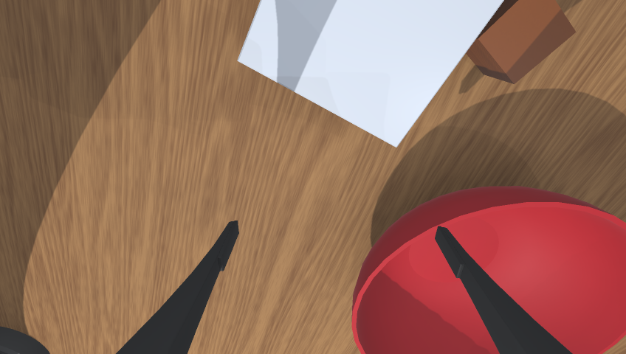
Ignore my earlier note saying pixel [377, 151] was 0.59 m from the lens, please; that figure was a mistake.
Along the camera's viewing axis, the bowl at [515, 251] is 0.24 m out.
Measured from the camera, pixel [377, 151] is 0.21 m away.
